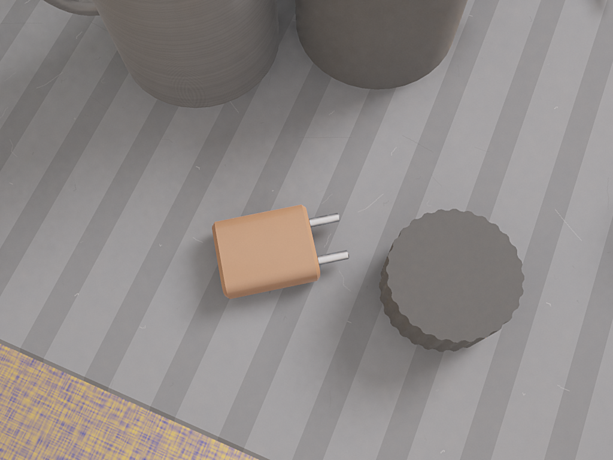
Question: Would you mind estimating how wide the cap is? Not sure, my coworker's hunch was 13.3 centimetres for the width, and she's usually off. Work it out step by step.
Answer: Depth ≈ 27.8 cm
Edge pixels: (386, 315), (511, 243)
Size in the image = √((511 - 386)² + (315 - 243)²) = 144 px
Focal length ≈ 630 px
Real size = depth · size in the image / focal length = 27.8 · 144 / 630 = 6.4 cm
